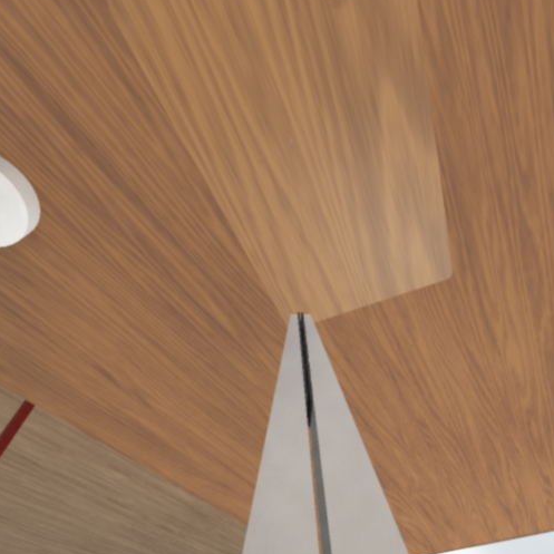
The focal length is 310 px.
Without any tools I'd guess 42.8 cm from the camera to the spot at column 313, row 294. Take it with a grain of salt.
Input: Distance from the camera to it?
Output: ~36 cm
